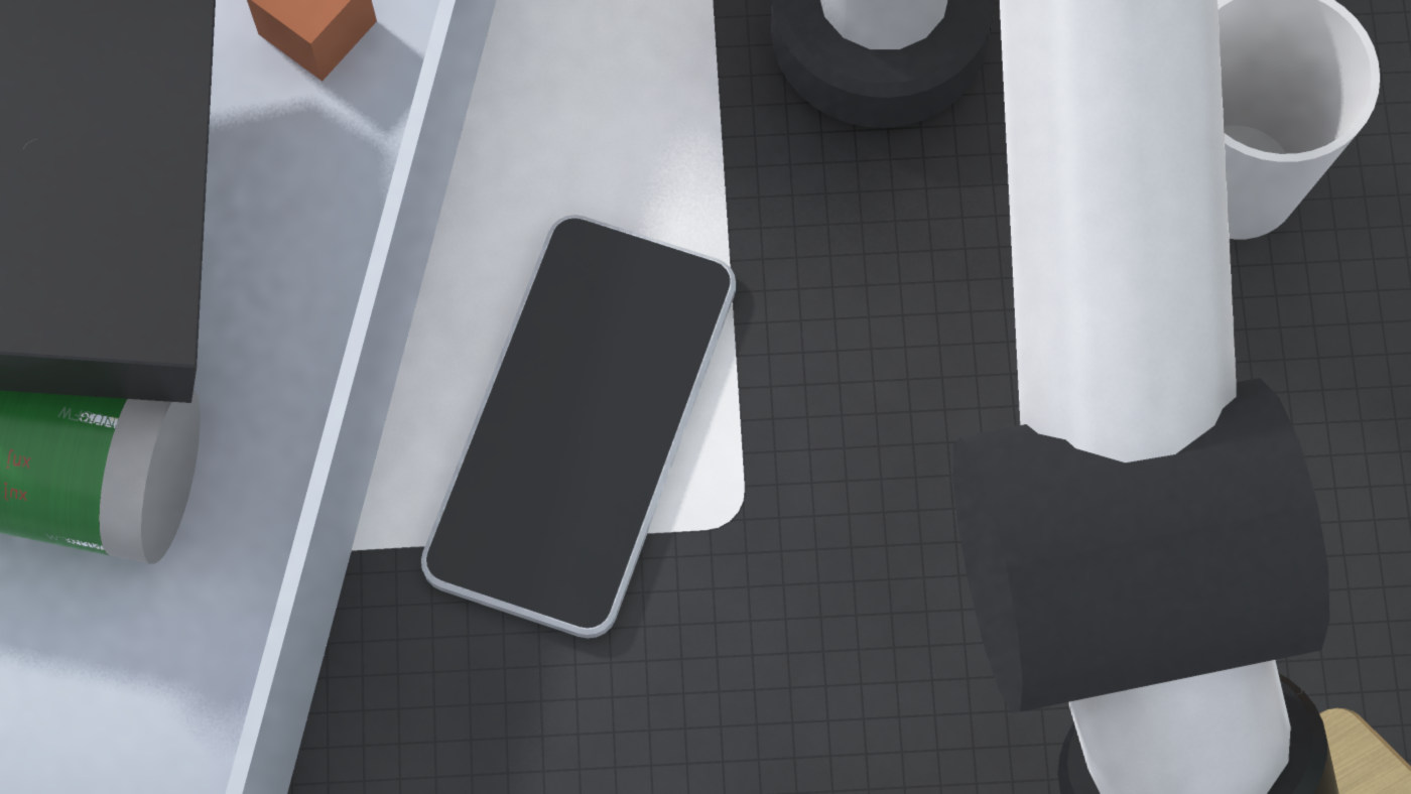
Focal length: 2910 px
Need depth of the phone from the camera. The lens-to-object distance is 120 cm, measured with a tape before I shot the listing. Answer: Using the given value, 120 cm.
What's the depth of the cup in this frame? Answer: It's 121.9 cm away.
